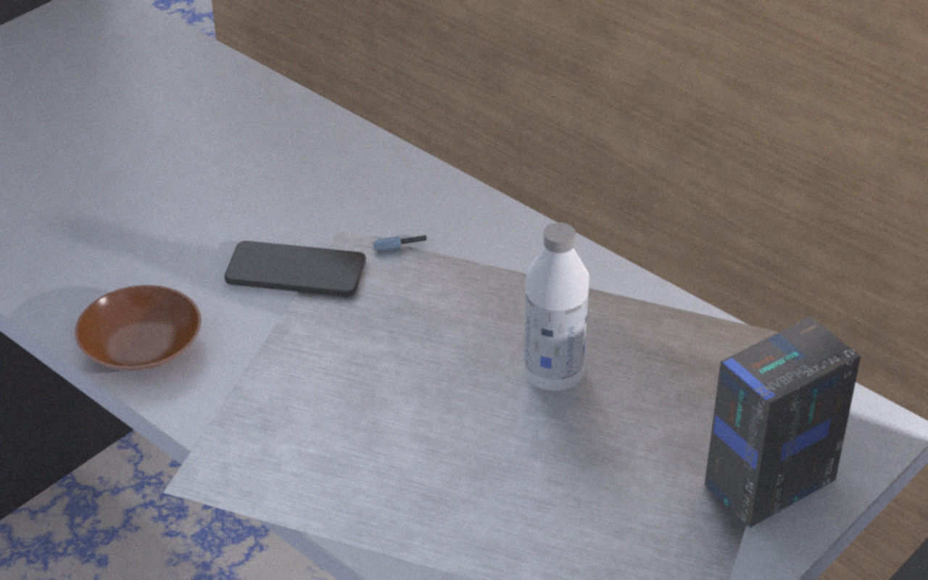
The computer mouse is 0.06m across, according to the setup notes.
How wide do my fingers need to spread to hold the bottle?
Approx. 0.06m

